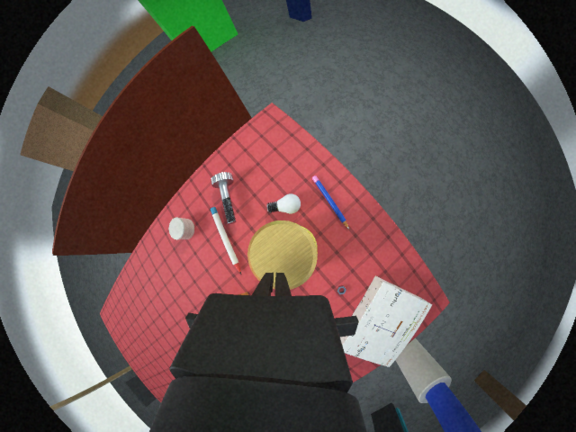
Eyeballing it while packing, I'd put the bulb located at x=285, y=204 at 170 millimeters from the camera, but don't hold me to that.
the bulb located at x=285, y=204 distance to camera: 276 millimeters
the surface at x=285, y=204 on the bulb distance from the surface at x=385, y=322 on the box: 234 millimeters
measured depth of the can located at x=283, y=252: 189 millimeters
